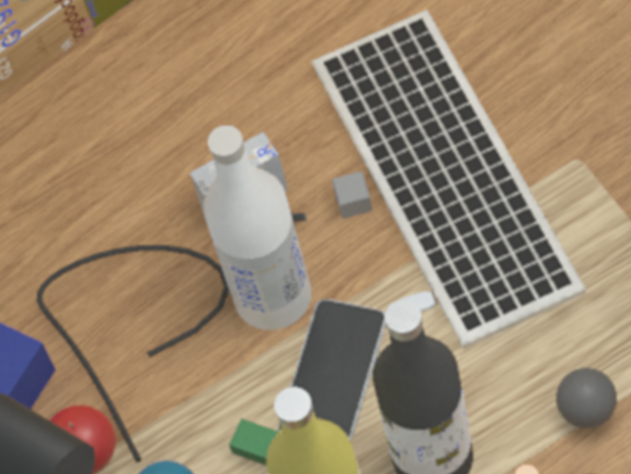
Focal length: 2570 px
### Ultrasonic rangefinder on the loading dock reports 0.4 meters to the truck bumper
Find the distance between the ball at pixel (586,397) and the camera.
2.35 meters

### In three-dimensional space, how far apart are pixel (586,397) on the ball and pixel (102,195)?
0.55 meters

